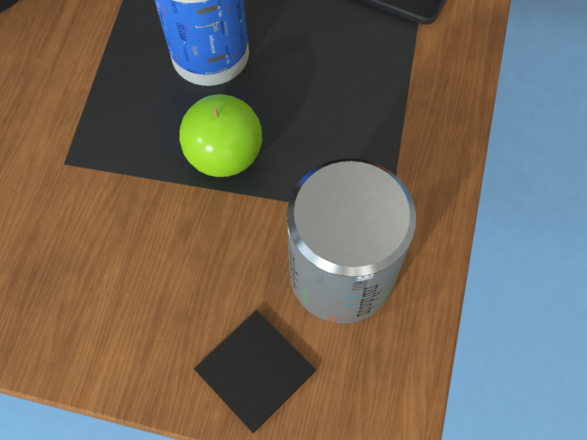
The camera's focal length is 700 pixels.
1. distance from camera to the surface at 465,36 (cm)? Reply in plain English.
Somewhere near 57.8 centimetres.
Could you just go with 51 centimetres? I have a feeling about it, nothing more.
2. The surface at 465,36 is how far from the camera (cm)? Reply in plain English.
57.8 centimetres.
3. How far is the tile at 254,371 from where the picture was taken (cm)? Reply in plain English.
Estimated at 46.5 centimetres.
